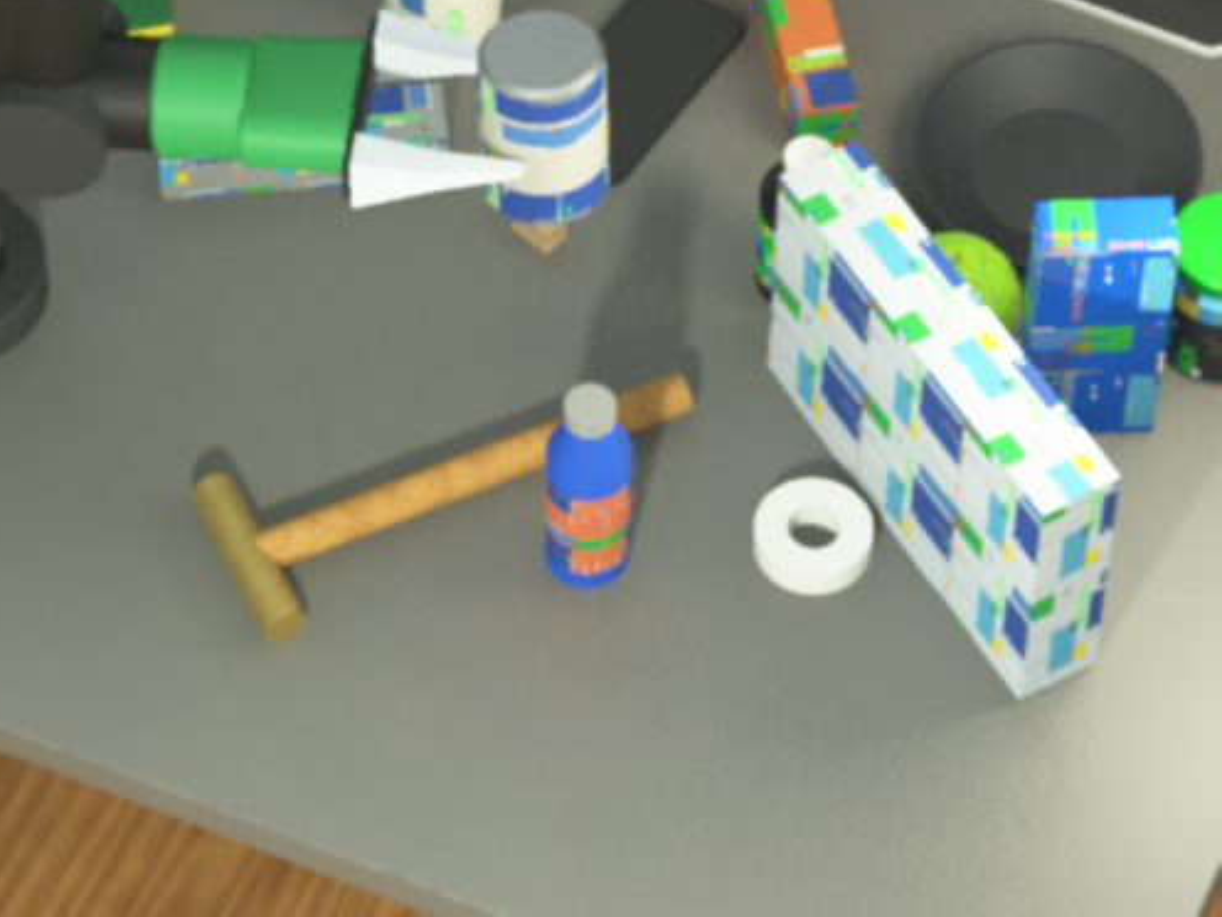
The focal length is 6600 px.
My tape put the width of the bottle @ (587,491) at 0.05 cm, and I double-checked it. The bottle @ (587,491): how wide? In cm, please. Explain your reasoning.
0.05 cm can't be right, so I'll go by the picture.
Depth: about 384.1 cm
Endpoints: (545, 486), (629, 486)
Size in the image = 629 - 545 = 84 px
Physical size = depth * size in the image / focal length = 384.1 * 84 / 6600 = 4.9 cm
